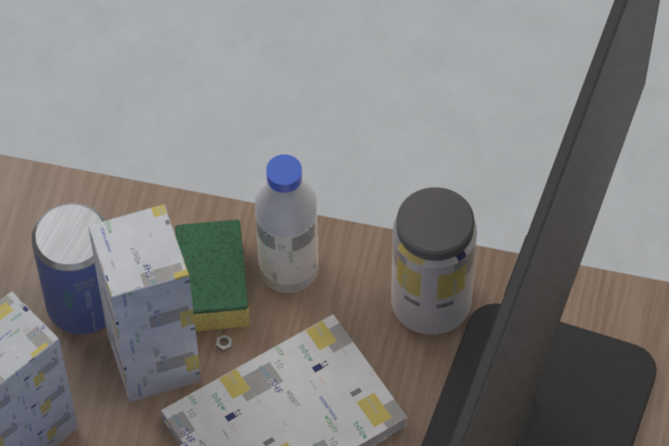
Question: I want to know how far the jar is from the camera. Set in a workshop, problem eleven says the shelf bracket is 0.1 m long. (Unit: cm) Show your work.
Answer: Physical size: about 6.9 cm
Edges: (392, 259), (474, 262)
Size in the image = sqrt((474 - 392)^2 + (262 - 259)^2) = 82 px
Focal length: about 2600 px
Depth = focal length * physical size / size in the image = 2600 * 6.9 / 82 = 218.8 cm
